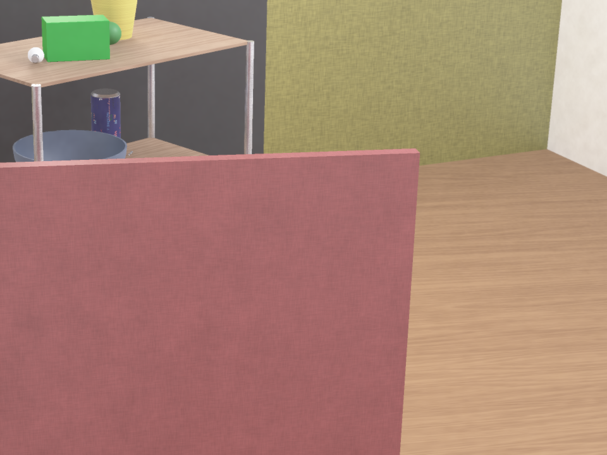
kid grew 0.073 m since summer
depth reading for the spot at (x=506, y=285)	4.32 m.
